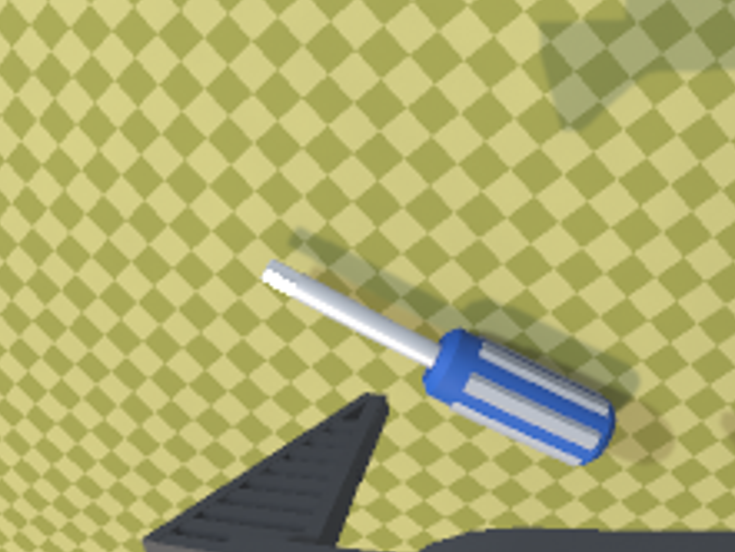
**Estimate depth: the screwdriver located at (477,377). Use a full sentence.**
The screwdriver located at (477,377) sits 257 mm from the camera.

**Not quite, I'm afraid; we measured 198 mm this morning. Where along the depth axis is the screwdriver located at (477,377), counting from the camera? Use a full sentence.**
The depth at the screwdriver located at (477,377) is 198 mm.

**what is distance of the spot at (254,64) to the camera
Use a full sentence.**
The depth of the spot at (254,64) is 192 mm.

